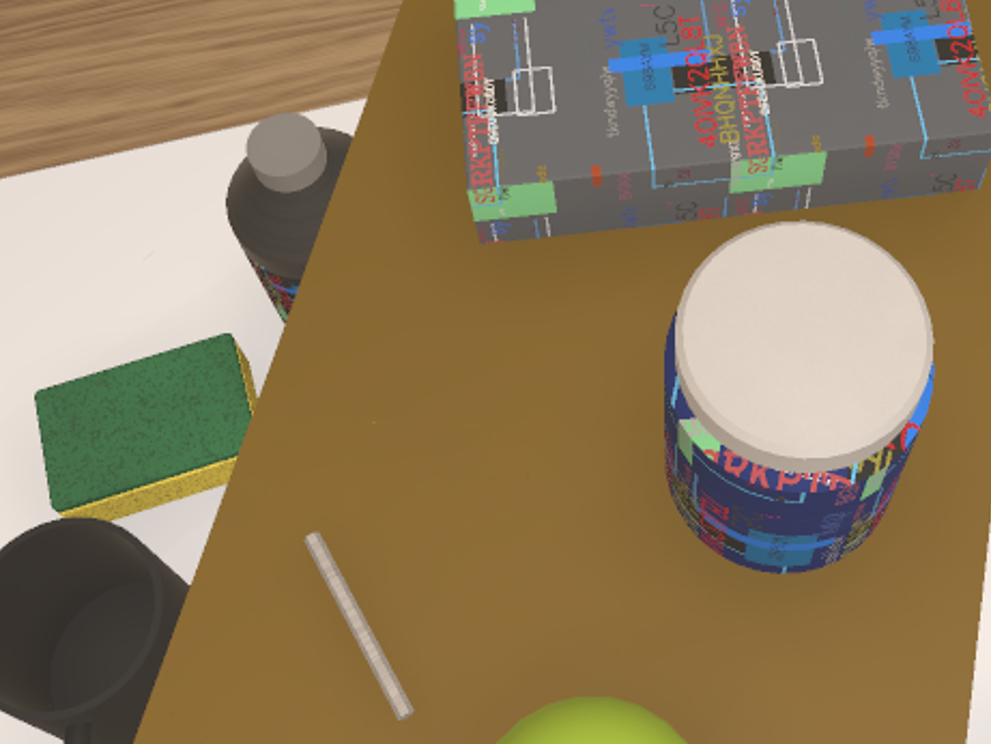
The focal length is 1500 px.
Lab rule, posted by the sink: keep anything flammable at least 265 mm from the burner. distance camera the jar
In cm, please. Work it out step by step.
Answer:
Real size ~ 6.8 cm
Edge pixels: (665, 397), (929, 397)
Size in pixels = 929 - 665 = 264 px
Depth = focal length * real size / size in pixels = 1500 * 6.8 / 264 = 38.6 cm
